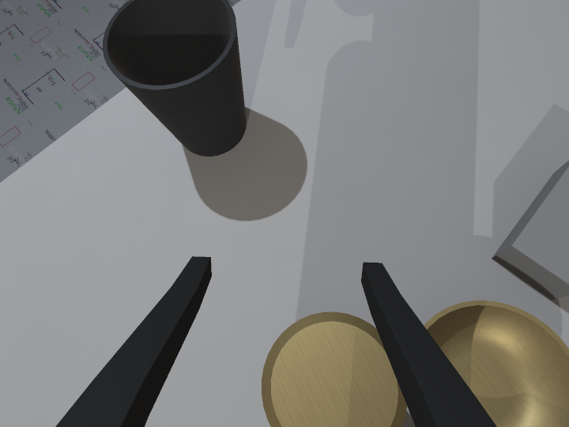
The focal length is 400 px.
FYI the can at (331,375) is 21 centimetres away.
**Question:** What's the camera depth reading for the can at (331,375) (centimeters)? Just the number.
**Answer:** 21

